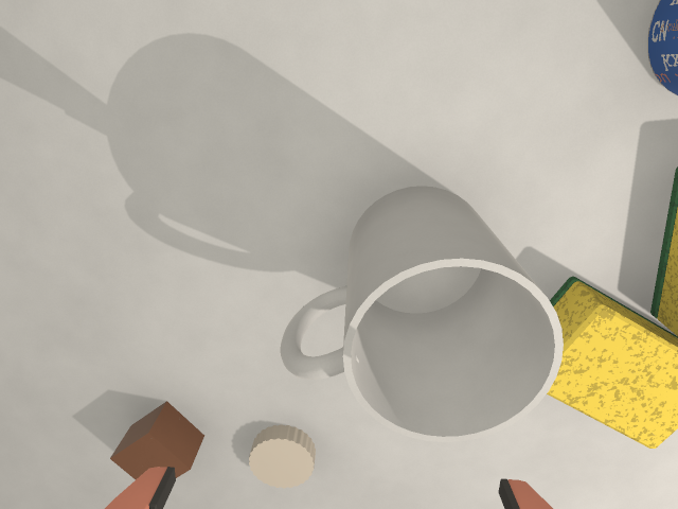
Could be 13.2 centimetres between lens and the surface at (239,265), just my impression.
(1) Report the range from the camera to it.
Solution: Approximately 27.7 centimetres
